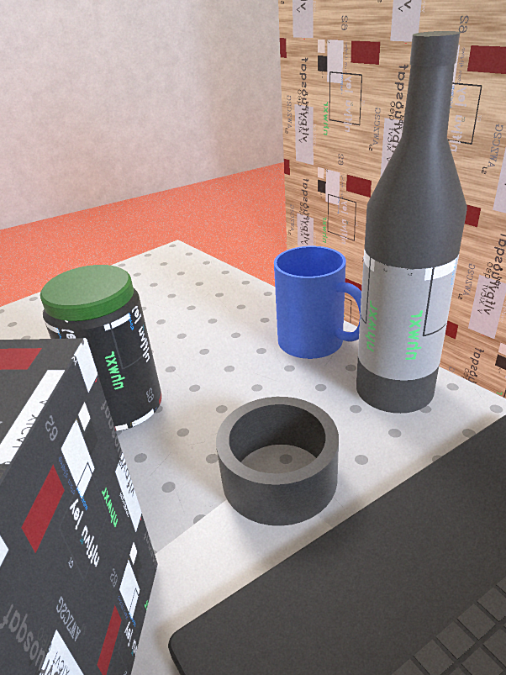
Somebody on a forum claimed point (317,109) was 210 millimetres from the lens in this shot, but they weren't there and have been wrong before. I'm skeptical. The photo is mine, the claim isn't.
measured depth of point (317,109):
856 millimetres
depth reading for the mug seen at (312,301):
528 millimetres
